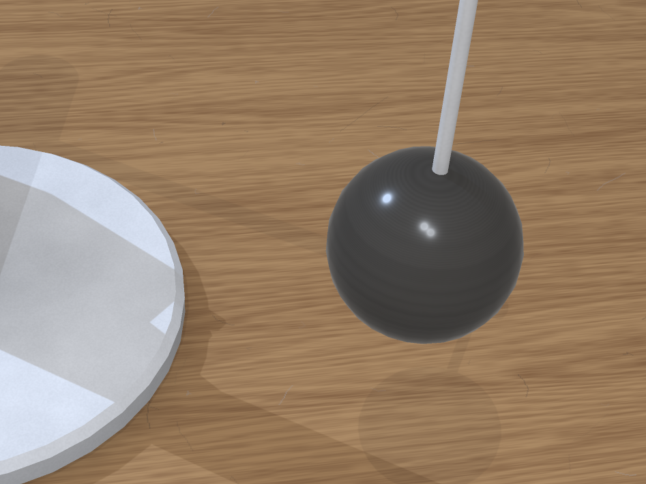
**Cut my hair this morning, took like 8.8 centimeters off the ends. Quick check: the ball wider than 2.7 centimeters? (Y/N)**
Y.

